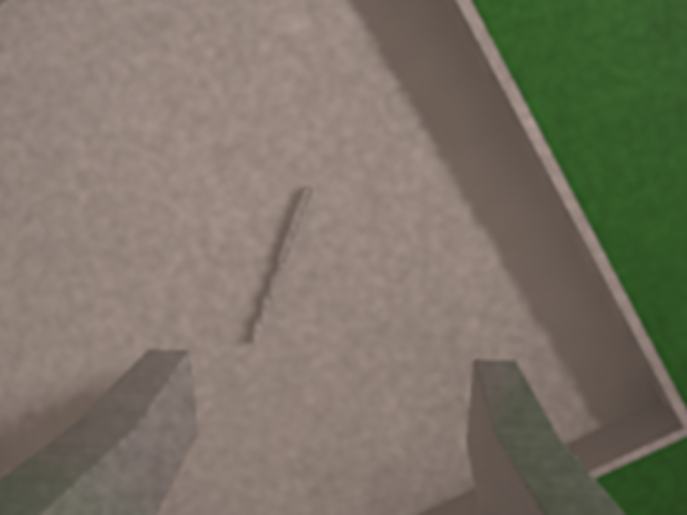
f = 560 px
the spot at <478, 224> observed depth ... 18 centimeters.
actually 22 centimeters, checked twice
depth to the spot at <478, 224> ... 22 centimeters.
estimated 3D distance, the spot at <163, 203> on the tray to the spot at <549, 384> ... 18 centimeters.
